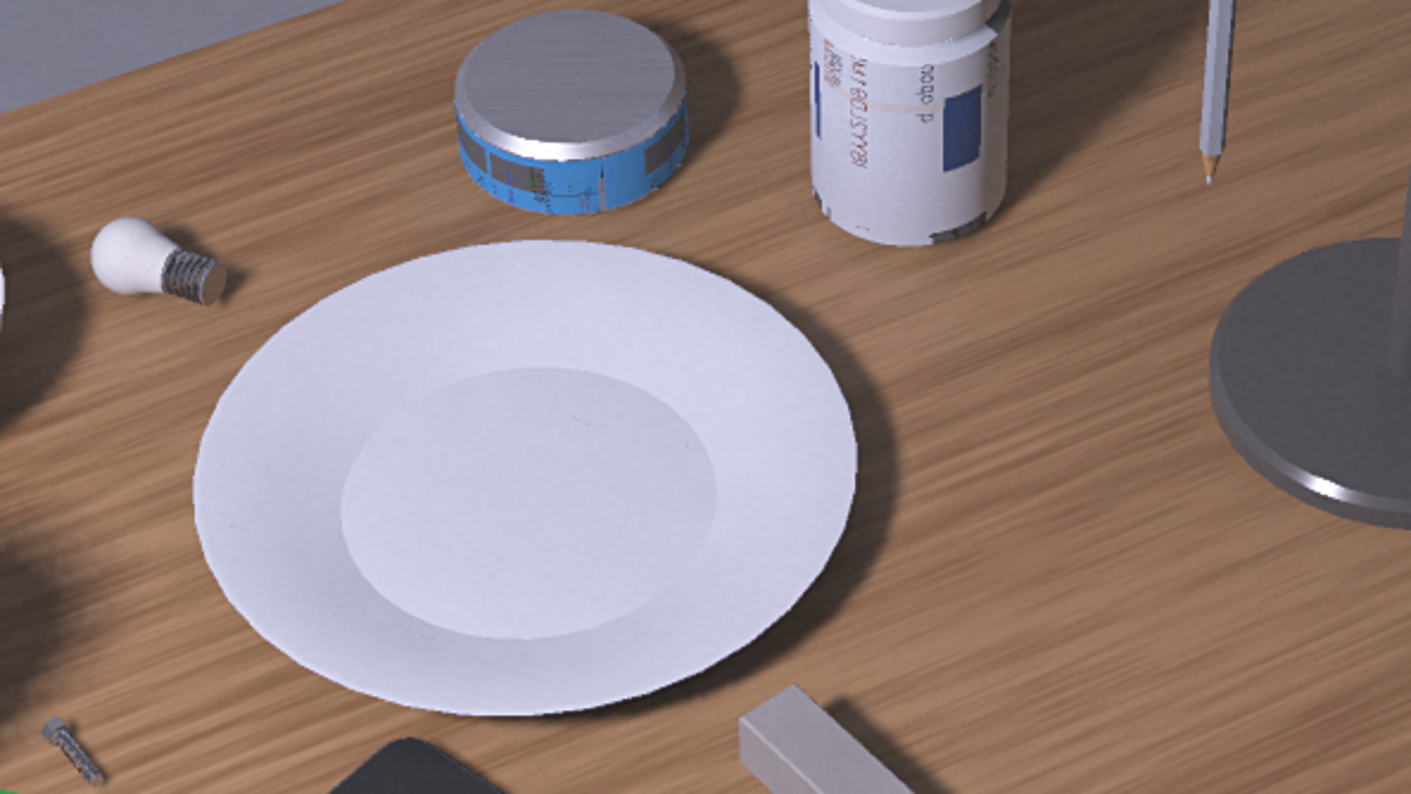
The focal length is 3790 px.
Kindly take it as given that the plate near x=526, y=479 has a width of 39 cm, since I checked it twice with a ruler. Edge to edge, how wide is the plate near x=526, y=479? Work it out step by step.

Physical size = 39.0 cm (from the question)
No estimate is needed, so the answer is 39.0 cm.
